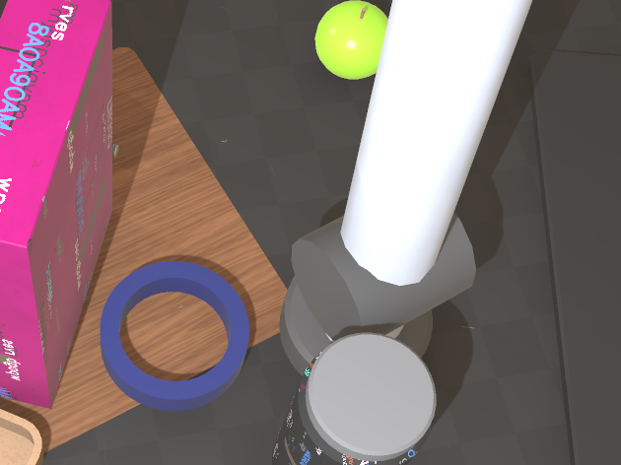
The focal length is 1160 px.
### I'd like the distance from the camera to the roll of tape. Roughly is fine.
0.81 m

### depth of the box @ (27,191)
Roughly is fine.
0.57 m

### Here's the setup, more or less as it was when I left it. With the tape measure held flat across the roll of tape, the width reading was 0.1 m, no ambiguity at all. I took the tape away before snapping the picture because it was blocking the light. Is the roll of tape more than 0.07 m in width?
yes

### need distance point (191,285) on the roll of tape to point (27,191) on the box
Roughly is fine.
0.25 m

